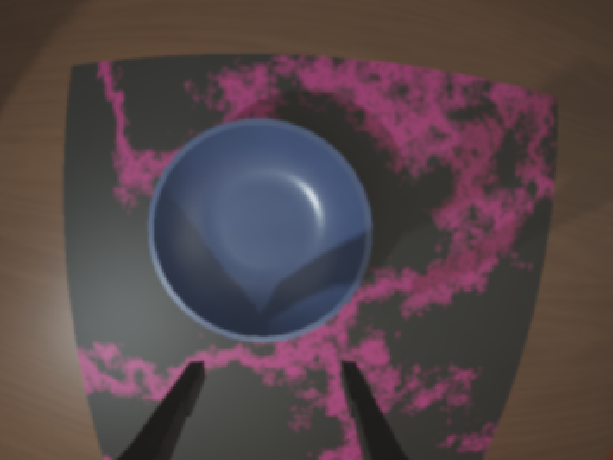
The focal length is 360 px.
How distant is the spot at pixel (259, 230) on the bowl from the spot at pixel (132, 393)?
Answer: Roughly 0.146 m in a straight line.
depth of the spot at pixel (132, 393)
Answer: 0.208 m from the camera.
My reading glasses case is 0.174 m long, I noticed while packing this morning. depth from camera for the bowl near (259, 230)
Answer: The camera is 0.185 m from the bowl near (259, 230).
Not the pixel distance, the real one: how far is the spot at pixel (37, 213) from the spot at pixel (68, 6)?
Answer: Around 0.138 m.
